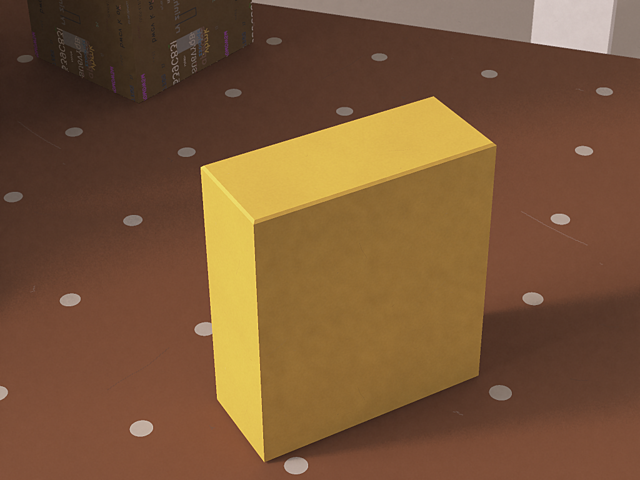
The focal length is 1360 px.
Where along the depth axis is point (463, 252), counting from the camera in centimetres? 42
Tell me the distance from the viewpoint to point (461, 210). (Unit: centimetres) 41
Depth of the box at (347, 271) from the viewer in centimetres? 40
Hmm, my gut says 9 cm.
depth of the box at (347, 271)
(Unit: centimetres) 40
